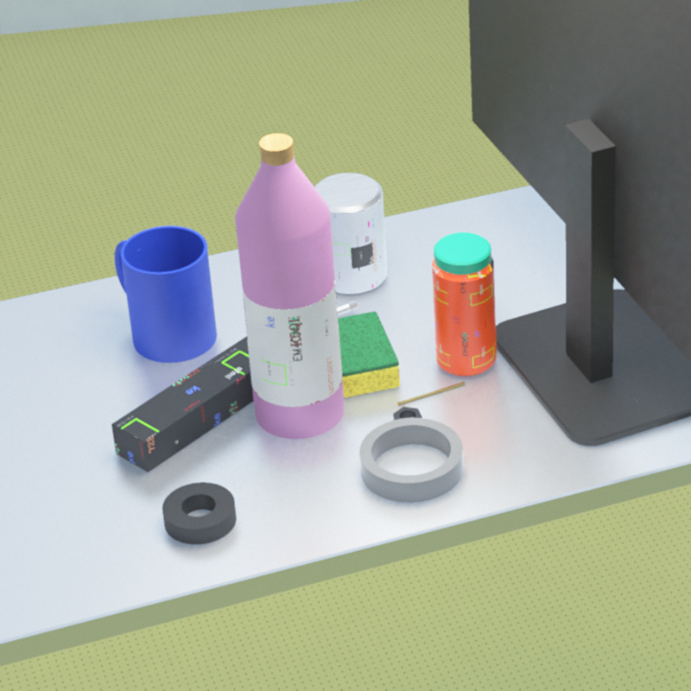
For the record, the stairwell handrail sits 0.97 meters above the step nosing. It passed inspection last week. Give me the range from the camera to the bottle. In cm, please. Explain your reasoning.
Physical size ≈ 8.7 cm
Opposite edges: (241, 290), (334, 282)
Size in pixels = √((334 - 241)² + (290 - 282)²) = 93 px
Focal length ≈ 2360 px
Distance from the camera = focal length · physical size / size in pixels = 2360 · 8.7 / 93 = 220.8 cm
